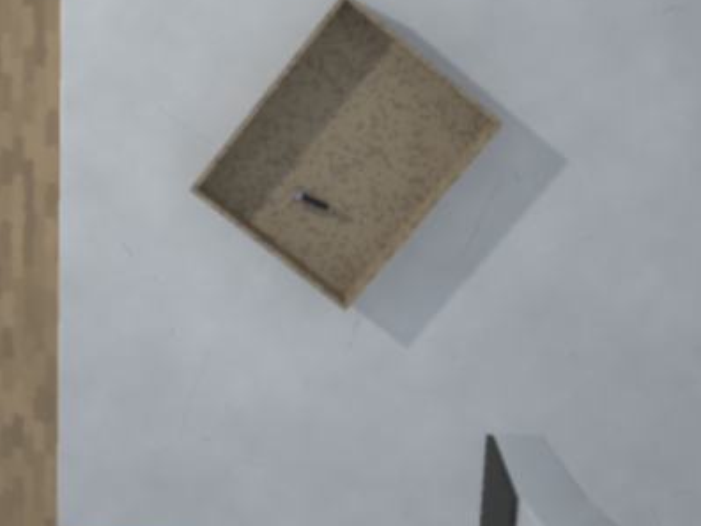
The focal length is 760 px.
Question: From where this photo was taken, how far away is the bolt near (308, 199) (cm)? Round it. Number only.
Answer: 41

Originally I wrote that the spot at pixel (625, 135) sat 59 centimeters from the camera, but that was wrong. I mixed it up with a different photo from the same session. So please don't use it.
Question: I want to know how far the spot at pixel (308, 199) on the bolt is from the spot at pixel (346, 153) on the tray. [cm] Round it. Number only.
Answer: 3

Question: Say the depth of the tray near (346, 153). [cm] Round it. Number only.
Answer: 41

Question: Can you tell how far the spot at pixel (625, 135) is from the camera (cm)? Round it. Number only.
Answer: 41

